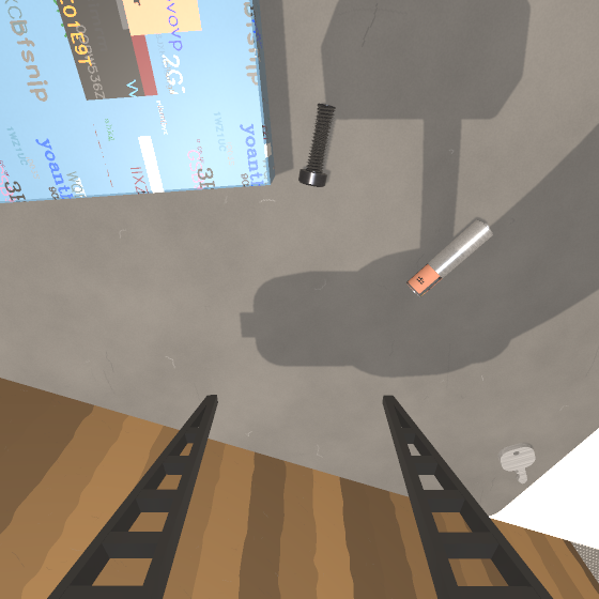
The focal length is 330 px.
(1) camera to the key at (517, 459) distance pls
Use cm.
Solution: 23.3 cm.
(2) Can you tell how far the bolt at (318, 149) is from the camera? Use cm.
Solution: 13.7 cm.
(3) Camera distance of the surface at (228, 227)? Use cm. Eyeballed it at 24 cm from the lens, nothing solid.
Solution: 16.1 cm.
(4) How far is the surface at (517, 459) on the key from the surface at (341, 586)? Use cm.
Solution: 40 cm.
